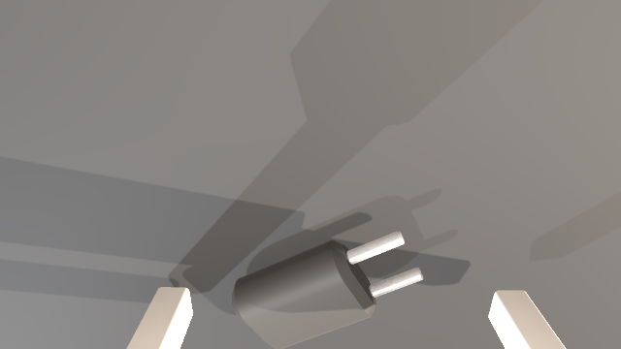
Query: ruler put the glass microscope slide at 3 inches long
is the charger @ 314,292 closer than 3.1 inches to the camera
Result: No
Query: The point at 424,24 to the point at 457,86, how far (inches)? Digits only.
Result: 0.8
